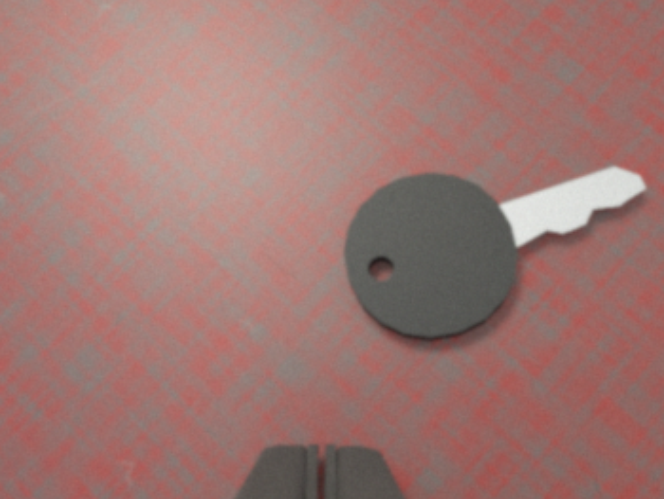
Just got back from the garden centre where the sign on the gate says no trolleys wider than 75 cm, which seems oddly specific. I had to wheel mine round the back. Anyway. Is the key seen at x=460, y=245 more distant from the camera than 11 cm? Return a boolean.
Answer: True
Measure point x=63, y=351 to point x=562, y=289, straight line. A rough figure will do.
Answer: The segment joining point x=63, y=351 and point x=562, y=289 has a length of 8 cm.
